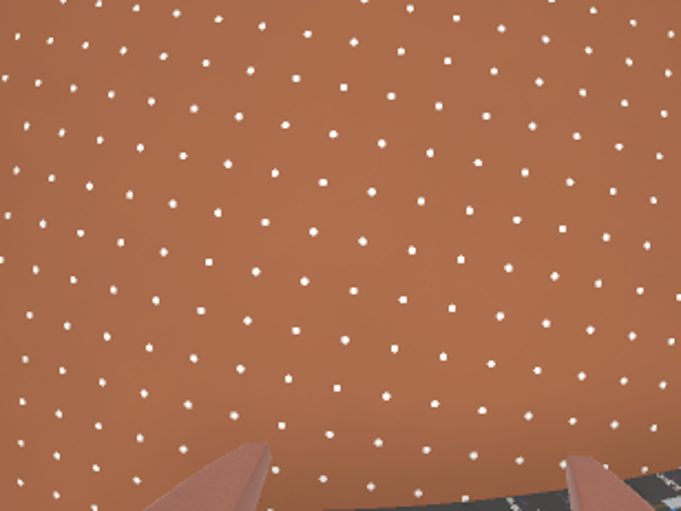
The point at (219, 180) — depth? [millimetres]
about 181 mm
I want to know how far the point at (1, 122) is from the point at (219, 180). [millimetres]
about 84 mm
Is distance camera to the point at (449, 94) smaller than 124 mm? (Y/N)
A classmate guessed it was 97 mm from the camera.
N
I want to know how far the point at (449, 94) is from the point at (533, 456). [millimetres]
about 116 mm
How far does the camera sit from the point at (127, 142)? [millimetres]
about 182 mm
